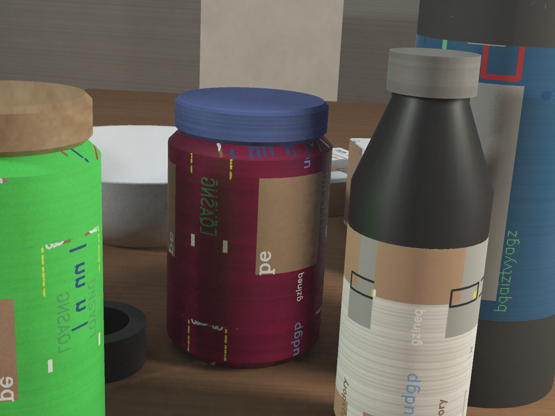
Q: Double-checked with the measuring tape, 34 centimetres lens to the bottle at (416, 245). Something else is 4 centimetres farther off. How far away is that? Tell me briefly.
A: That would be 38 centimetres.
